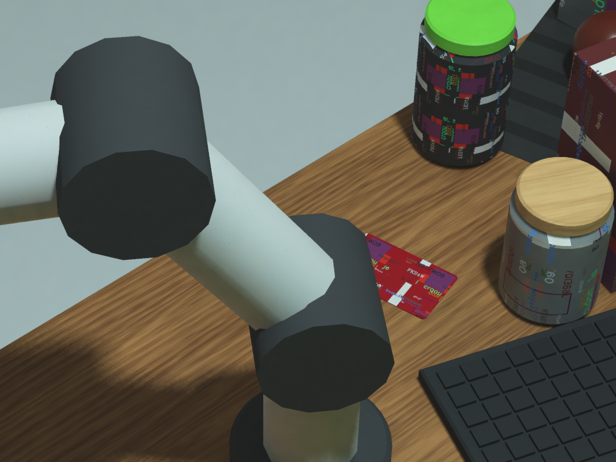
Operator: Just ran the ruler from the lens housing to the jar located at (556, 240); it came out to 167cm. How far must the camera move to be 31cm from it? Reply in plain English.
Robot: Going by the figure you gave, it's 136cm.
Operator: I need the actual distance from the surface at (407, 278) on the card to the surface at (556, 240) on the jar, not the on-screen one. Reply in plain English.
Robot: In the real scene, the surface at (407, 278) on the card and the surface at (556, 240) on the jar are separated by 18.9cm, point to point.
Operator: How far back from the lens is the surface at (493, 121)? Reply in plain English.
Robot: The z-distance from the camera to the surface at (493, 121) is 186.9cm.
